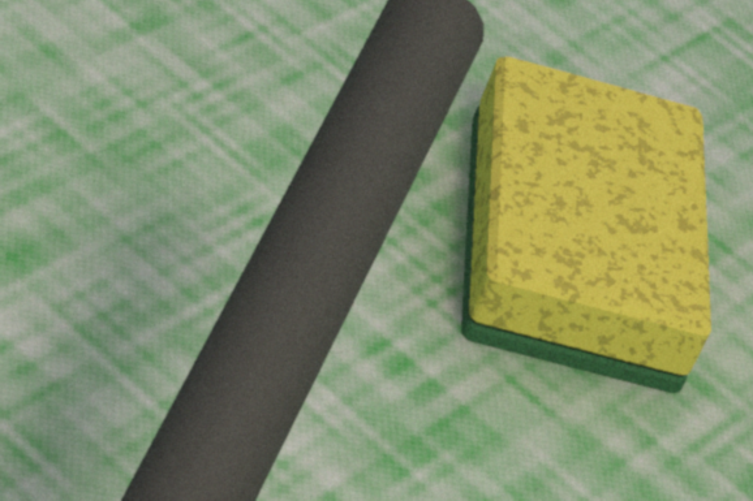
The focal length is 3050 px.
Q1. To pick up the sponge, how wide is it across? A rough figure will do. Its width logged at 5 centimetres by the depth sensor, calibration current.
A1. Measured across, the sponge comes to 5 centimetres.

